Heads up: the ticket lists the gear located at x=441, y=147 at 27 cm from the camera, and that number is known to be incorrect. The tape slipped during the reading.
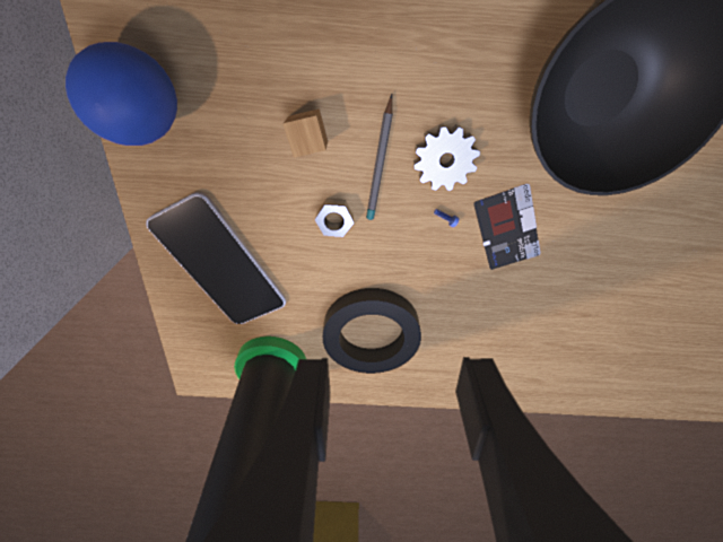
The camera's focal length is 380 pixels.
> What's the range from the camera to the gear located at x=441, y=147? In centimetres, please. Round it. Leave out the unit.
33
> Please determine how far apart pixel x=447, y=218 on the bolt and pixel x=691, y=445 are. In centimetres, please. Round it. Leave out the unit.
226
